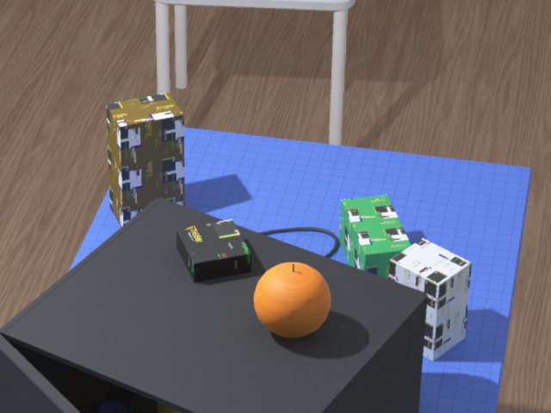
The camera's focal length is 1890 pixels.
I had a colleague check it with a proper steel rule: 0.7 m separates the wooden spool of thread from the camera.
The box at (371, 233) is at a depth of 2.51 m.
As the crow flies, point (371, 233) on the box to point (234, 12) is 2.45 m.
